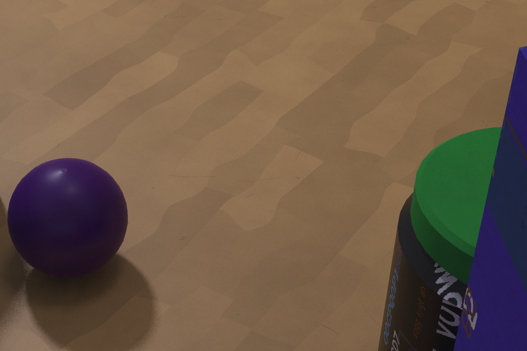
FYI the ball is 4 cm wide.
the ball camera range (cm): 36
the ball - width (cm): 4
